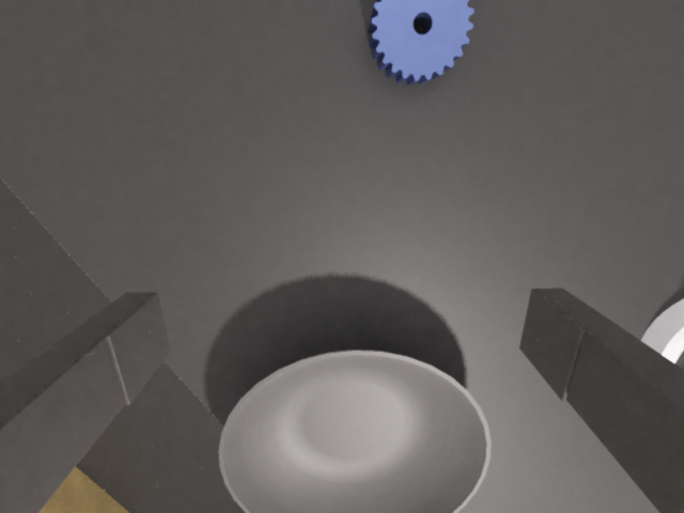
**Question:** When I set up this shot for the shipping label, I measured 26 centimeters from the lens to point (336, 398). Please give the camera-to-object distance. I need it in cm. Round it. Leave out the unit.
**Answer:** 26

